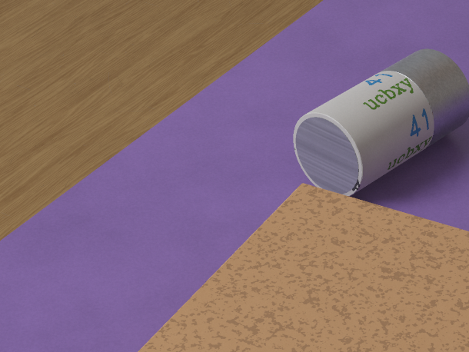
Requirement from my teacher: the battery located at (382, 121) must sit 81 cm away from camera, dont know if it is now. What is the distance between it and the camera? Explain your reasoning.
True span ≈ 5.5 cm
Opposite edges: (303, 170), (461, 70)
Span in the image = √((461 - 303)² + (170 - 70)²) = 187 px
Focal length ≈ 1570 px
Depth = focal length × true span / span in the image = 1570 × 5.5 / 187 = 46.2 cm
